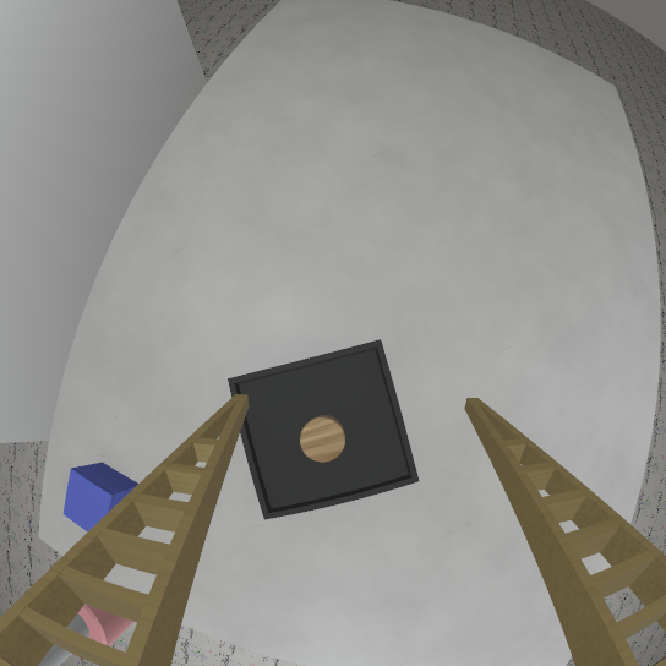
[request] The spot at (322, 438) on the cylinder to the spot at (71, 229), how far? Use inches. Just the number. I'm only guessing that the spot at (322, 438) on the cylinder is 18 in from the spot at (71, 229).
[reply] 22.5
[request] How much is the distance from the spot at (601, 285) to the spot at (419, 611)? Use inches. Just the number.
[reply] 13.9
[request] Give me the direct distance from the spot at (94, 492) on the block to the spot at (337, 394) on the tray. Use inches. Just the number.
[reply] 8.2
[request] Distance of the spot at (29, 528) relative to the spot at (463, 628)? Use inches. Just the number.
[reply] 64.2
